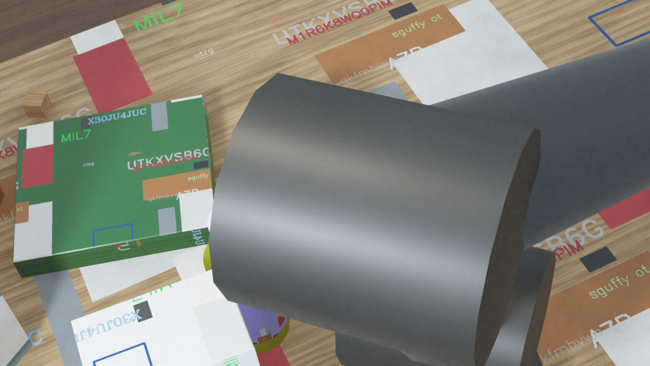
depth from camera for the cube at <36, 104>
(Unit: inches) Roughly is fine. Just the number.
40
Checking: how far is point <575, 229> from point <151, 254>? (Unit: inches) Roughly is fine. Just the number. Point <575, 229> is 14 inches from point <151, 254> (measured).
14
